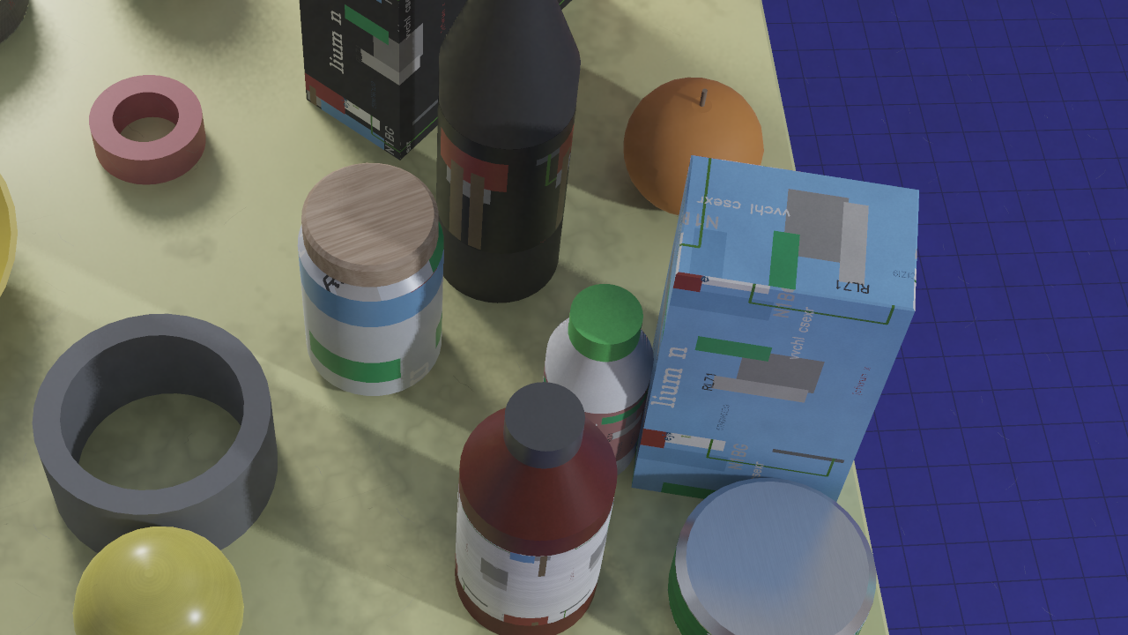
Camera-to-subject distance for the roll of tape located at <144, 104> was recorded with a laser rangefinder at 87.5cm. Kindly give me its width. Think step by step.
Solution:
Depth ≈ 87.5 cm (from the question)
Edges: (93, 140), (203, 118)
Span in the image = √((203 − 93)² + (140 − 118)²) = 112 px
Focal length ≈ 1790 px
True span = depth × span in the image ÷ focal length = 87.5 × 112 ÷ 1790 = 5.5 cm
